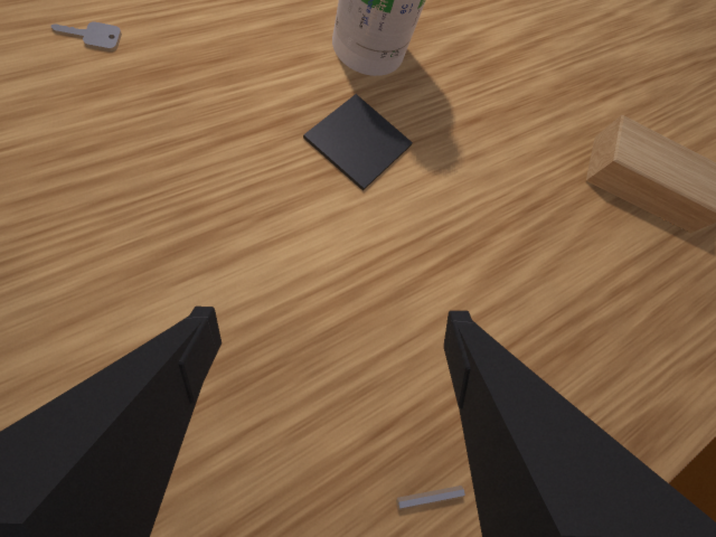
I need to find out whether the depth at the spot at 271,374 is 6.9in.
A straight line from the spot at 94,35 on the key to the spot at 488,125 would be 11.8in long.
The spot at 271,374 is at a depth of 9.2in.
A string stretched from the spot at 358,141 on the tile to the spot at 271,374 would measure 6.9in.
